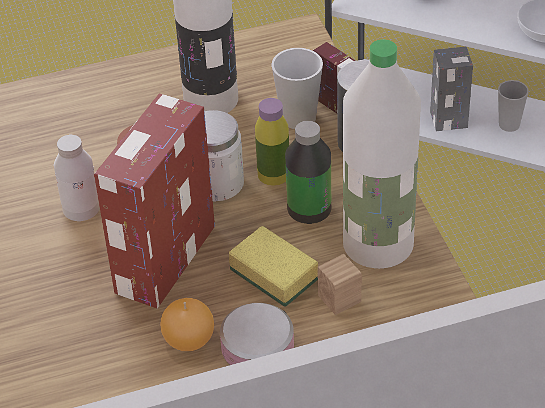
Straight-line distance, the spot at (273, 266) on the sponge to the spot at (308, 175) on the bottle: 0.12 m.
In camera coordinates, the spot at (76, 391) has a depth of 1.64 m.
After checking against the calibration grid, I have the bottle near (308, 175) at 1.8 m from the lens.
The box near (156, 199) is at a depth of 1.67 m.
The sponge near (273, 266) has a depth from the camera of 1.77 m.
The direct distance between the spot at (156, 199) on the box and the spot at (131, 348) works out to 0.19 m.
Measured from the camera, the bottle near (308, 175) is 1.8 m away.
